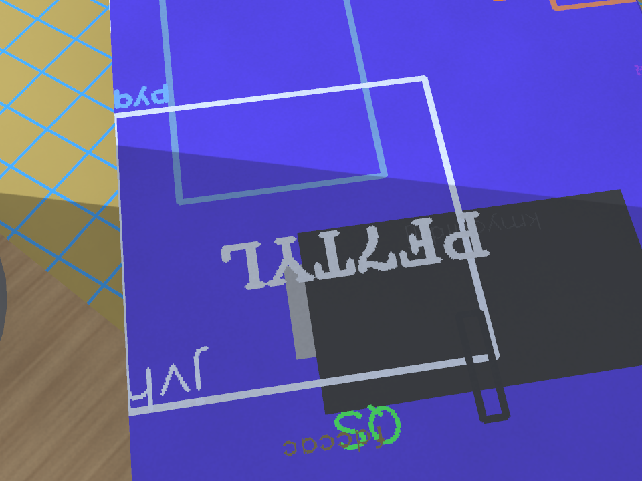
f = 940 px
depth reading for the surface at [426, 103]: 0.232 m
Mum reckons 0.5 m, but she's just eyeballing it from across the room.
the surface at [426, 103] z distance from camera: 0.232 m
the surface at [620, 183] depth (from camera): 0.219 m
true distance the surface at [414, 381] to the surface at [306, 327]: 0.026 m
